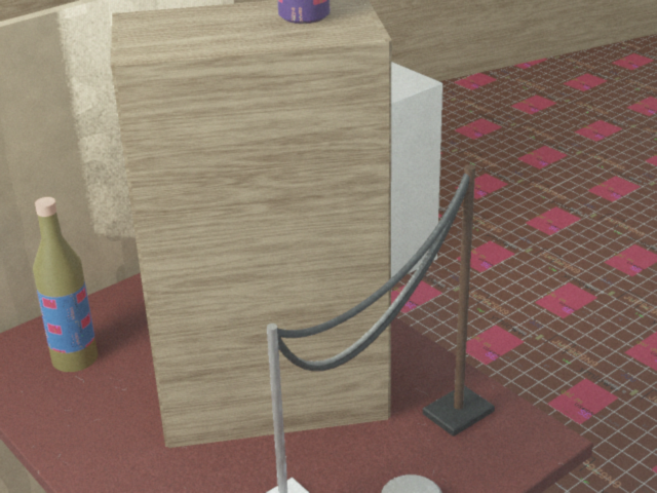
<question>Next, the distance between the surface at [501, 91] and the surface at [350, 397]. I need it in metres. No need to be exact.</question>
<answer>2.8</answer>
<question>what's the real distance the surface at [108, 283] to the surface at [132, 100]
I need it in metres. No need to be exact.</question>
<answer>0.8</answer>
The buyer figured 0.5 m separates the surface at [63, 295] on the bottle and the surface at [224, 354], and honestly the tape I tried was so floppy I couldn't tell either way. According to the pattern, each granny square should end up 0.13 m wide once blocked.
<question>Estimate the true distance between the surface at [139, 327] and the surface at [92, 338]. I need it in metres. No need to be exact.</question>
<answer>0.1</answer>
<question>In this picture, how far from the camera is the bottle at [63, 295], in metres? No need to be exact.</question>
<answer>1.7</answer>
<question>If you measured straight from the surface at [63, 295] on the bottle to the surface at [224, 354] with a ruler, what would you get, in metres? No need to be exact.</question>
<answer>0.3</answer>
